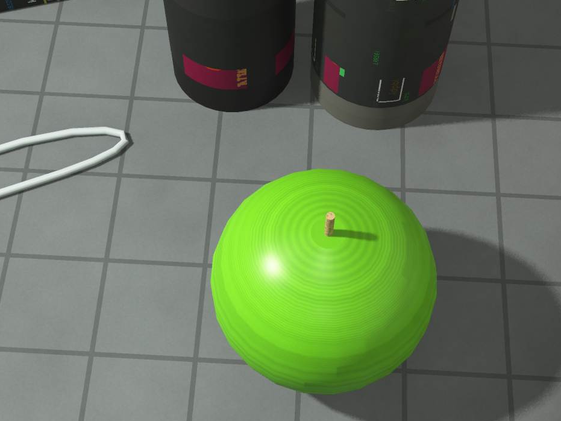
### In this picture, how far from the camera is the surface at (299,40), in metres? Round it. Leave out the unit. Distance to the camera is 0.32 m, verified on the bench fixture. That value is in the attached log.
0.32

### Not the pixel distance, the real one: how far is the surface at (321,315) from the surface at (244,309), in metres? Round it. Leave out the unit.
0.02

